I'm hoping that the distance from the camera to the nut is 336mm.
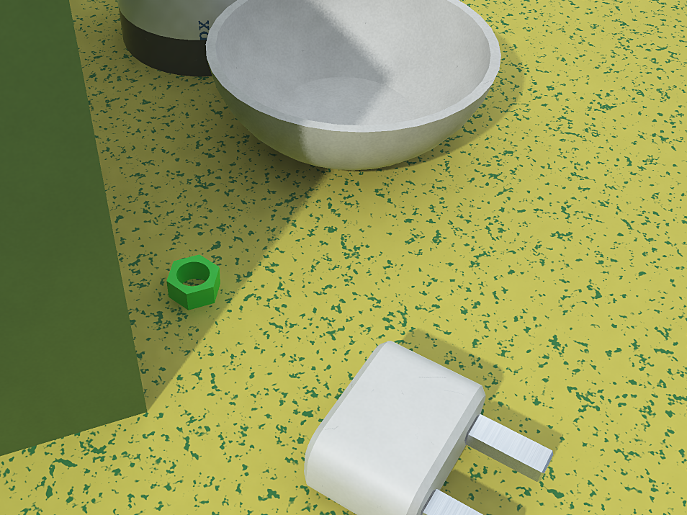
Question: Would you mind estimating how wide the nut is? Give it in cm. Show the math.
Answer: Distance from the camera ≈ 22.1 cm
Opposite edges: (168, 288), (219, 276)
Size in the image = √((219 - 168)² + (288 - 276)²) = 52 px
Focal length ≈ 830 px
Physical size = distance from the camera × size in the image / focal length = 22.1 × 52 / 830 = 1.4 cm
